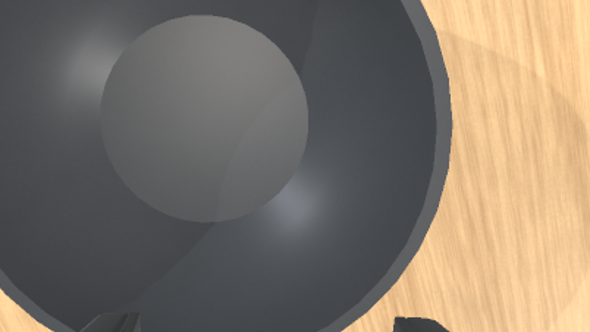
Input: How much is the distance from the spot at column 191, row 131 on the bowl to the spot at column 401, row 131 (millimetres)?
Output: 52
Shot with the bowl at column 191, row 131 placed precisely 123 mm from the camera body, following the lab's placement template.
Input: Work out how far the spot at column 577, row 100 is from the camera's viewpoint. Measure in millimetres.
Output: 134
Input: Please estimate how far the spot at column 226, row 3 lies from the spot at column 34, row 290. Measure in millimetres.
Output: 74
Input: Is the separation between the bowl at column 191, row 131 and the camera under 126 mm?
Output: yes
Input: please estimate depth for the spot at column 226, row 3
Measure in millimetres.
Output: 114
